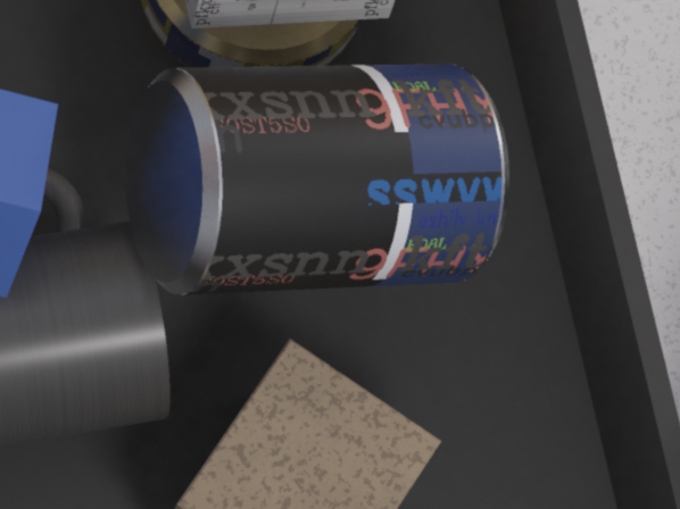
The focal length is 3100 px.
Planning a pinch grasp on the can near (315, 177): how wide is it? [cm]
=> 7.2 cm
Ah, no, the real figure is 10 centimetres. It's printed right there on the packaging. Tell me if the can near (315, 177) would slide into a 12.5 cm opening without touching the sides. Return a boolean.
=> True
